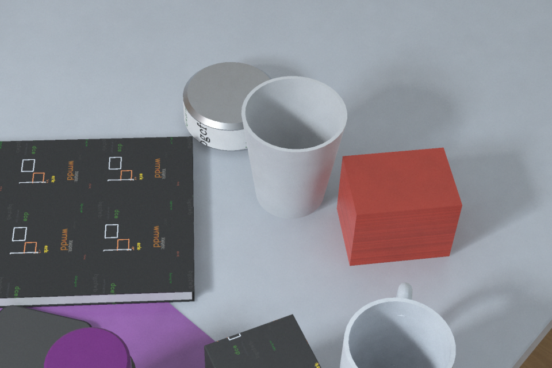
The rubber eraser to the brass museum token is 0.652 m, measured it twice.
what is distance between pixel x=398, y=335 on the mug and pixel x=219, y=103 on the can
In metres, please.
0.285
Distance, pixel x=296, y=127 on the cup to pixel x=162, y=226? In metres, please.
0.141
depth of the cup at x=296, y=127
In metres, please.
0.879
